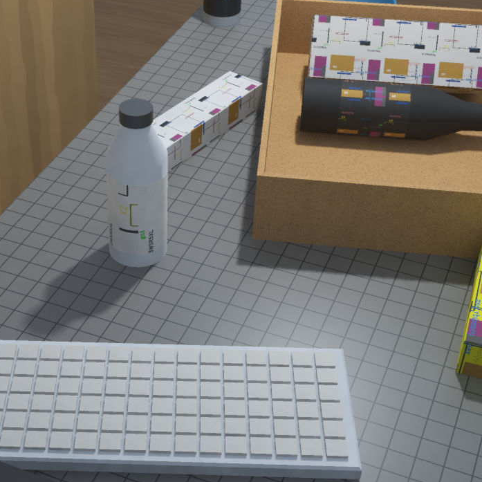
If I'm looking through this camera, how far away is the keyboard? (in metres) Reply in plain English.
The depth is 0.771 metres.

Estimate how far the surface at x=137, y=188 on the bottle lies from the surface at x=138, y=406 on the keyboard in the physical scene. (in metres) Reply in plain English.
About 0.208 metres, straight-line.

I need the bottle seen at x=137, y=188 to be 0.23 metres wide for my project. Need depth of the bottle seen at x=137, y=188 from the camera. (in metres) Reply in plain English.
Depth: 0.873 metres.

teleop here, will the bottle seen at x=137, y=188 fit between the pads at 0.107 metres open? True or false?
true

